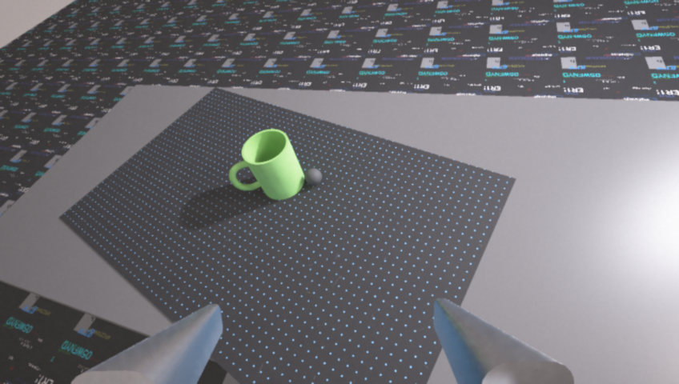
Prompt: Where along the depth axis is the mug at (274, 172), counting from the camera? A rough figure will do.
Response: 48 centimetres.

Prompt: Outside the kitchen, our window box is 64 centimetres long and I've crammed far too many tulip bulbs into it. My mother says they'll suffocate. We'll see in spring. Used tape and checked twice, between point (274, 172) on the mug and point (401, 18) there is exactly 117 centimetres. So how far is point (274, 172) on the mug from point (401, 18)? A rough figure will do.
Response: 117 centimetres.

